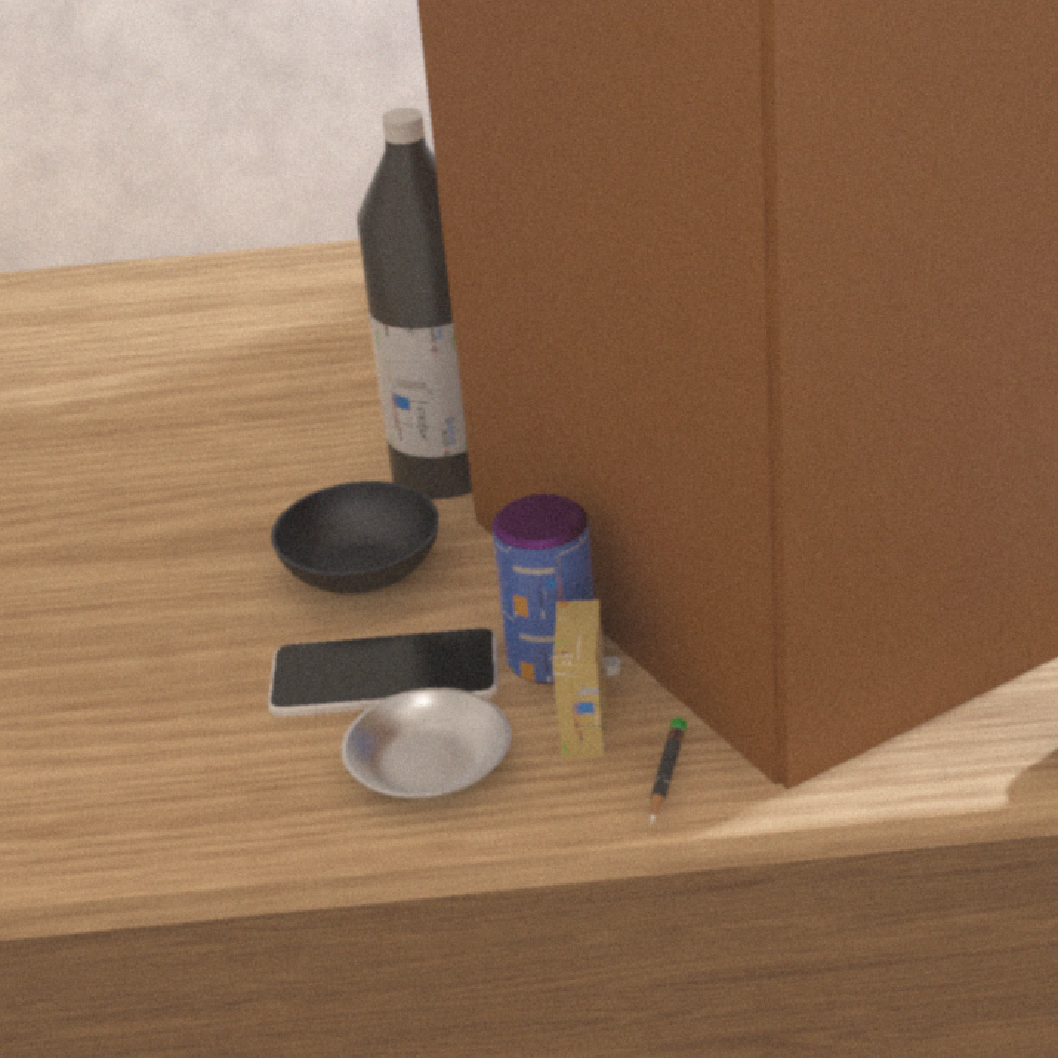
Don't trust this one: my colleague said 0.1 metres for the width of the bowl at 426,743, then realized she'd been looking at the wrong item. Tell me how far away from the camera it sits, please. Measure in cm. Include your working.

True size ≈ 11.1 cm
Endpoints: (342, 743), (508, 743)
Size in the image = 508 - 342 = 166 px
Focal length ≈ 2100 px
Distance from the camera = focal length * true size / size in the image = 2100 * 11.1 / 166 = 140.4 cm
